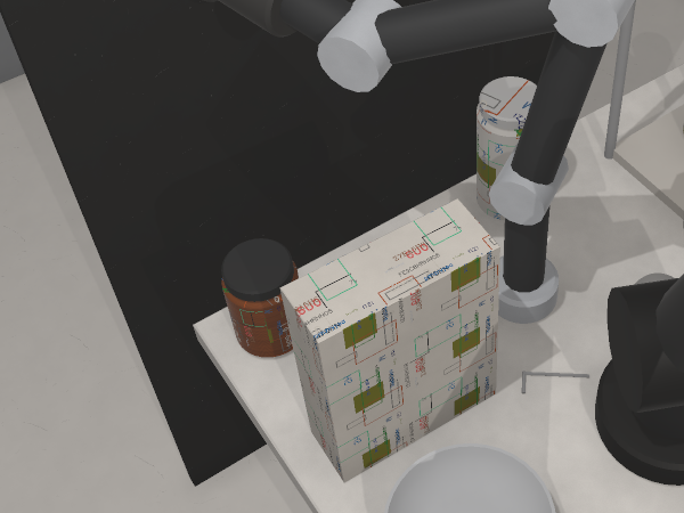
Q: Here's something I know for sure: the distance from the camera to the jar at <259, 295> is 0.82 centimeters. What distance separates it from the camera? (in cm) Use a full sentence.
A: About 100.3 centimeters, going by the photo. Is 0.82 centimeters a typo?
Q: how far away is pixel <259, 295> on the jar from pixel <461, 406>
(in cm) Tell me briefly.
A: It comes to 20.6 centimeters.
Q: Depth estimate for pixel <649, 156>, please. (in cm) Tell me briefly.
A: That's 117.9 centimeters.
